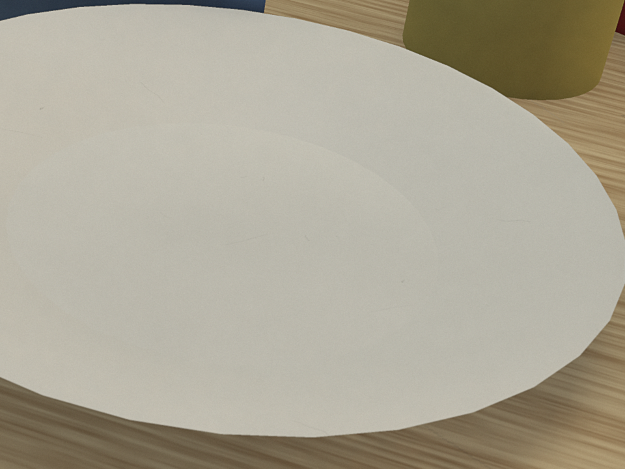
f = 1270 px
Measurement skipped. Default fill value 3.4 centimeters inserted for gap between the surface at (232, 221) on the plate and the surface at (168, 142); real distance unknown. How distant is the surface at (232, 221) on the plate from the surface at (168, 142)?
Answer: 3.5 centimeters or so.
